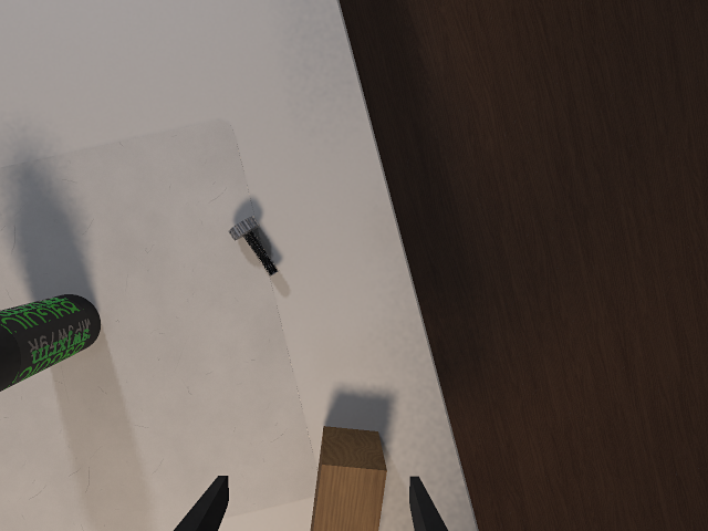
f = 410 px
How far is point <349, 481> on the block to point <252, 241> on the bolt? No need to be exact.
approx. 20cm
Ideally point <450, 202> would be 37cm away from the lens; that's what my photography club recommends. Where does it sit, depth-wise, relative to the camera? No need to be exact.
approx. 106cm
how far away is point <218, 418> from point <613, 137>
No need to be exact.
approx. 116cm
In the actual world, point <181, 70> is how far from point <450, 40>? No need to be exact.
approx. 88cm
